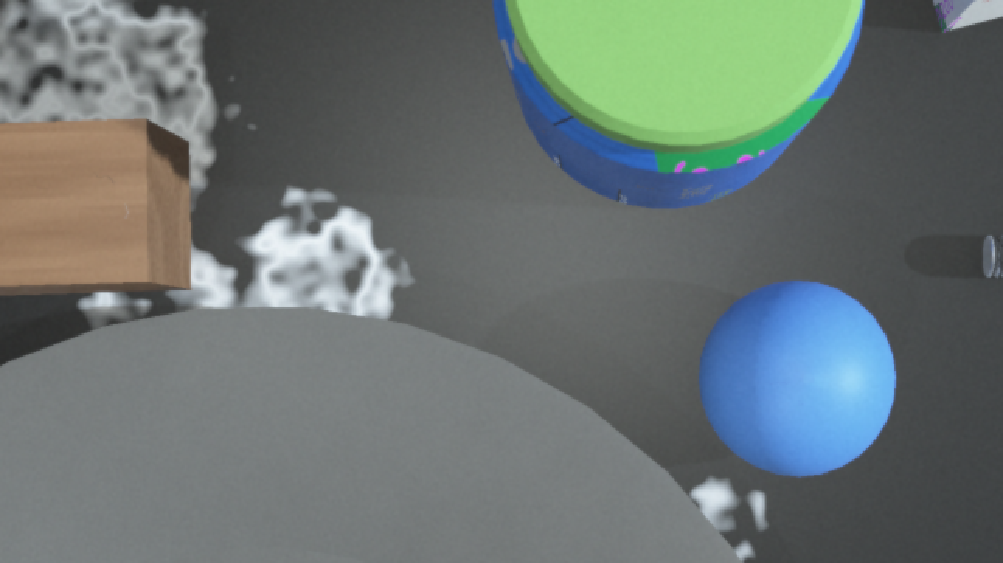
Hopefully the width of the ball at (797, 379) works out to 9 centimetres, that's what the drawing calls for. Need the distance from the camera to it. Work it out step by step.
True span ≈ 4.1 cm
Edge pixels: (699, 378), (895, 378)
Span in the image = 895 − 699 = 196 px
Focal length ≈ 1640 px
Depth = focal length × true span ÷ span in the image = 1640 × 4.1 ÷ 196 = 34.3 cm
